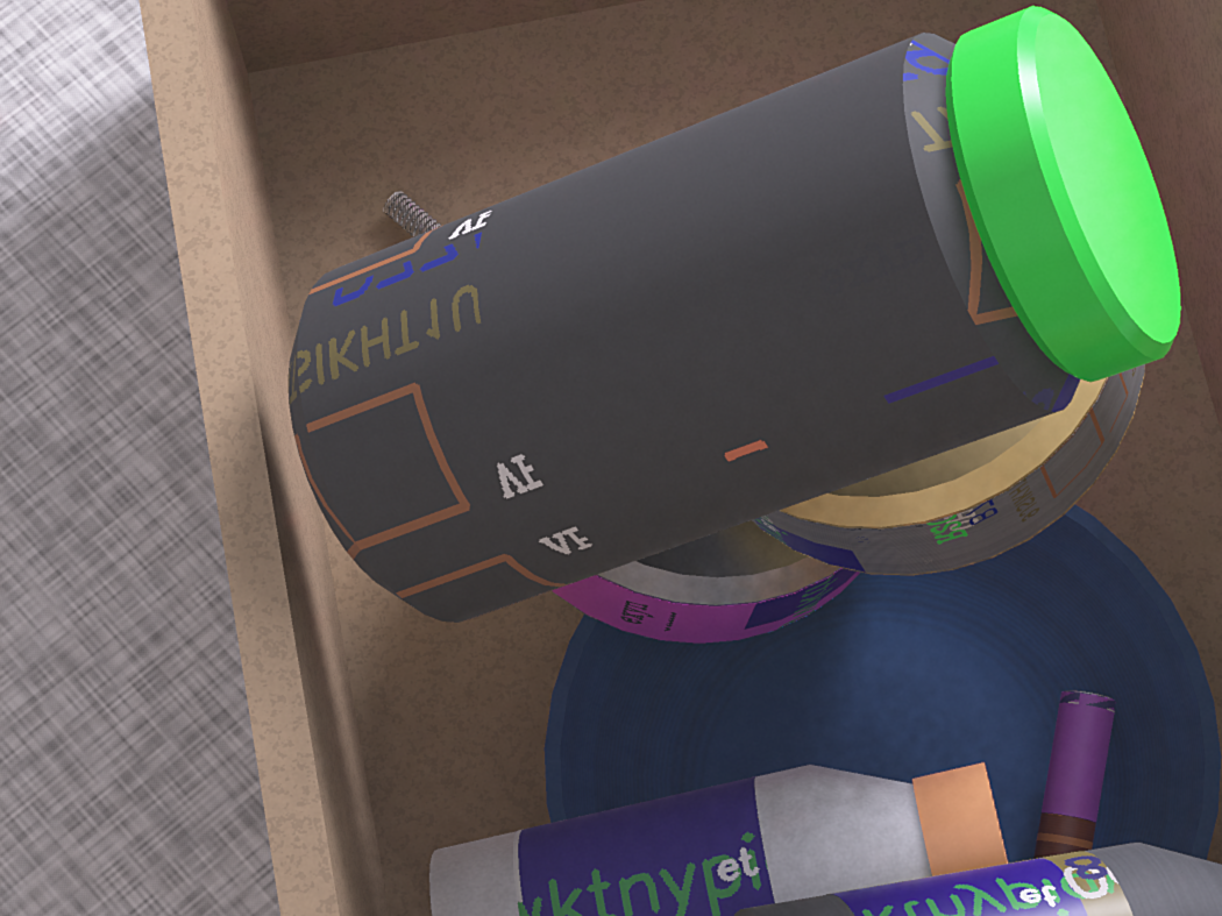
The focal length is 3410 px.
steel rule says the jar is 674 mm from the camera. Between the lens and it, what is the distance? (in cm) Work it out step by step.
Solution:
Distance from the camera ~ 67.4 cm (given)
There's nothing to calculate: the depth is 67.4 cm.
